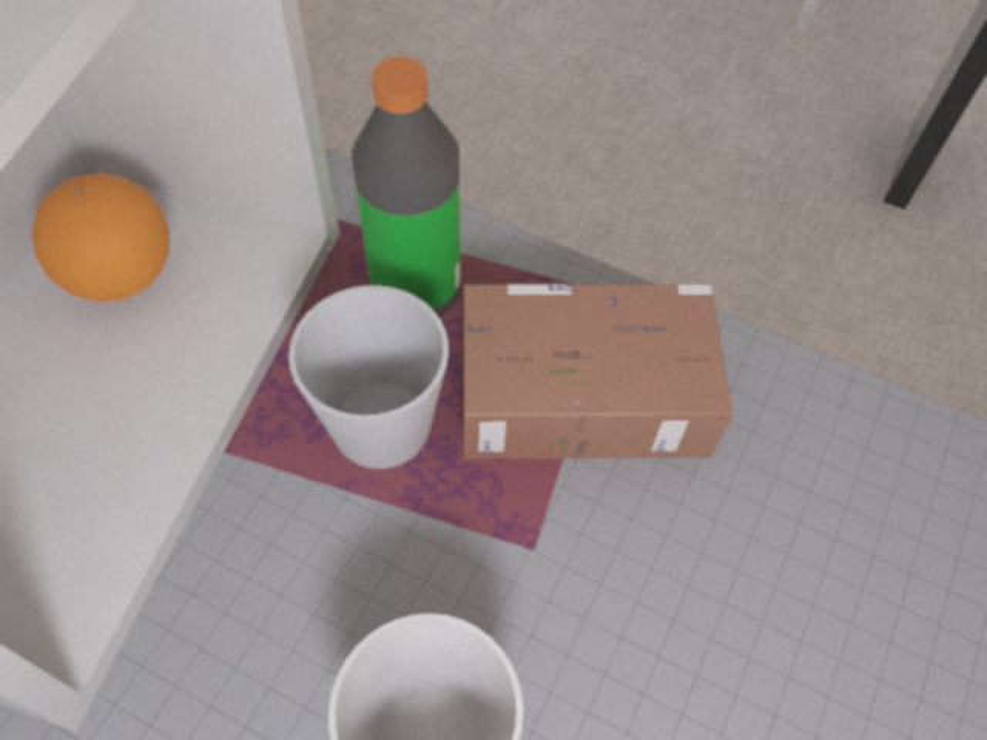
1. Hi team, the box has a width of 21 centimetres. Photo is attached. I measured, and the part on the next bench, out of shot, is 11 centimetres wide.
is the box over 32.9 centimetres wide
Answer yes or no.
No
